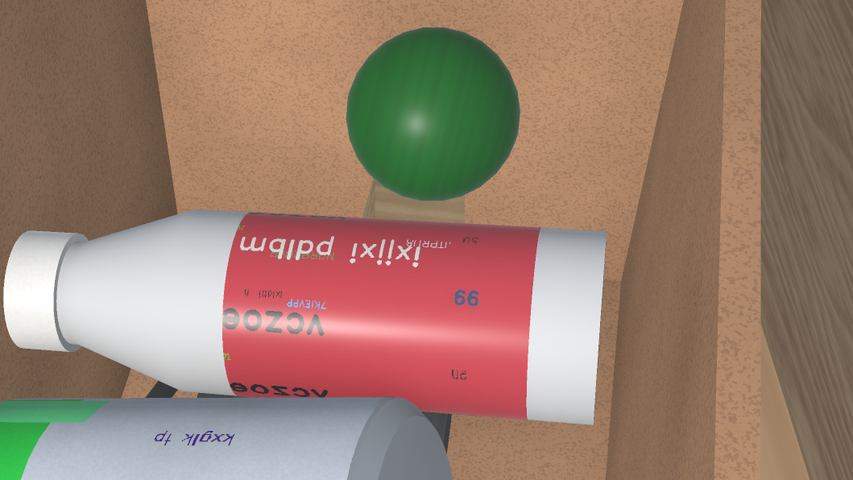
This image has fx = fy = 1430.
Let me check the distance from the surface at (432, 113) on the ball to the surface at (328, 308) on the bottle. approximately 13.8 cm
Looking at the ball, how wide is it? approximately 5.5 cm
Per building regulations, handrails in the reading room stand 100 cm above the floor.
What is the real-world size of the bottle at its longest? approximately 14.2 cm
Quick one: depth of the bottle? approximately 32.2 cm
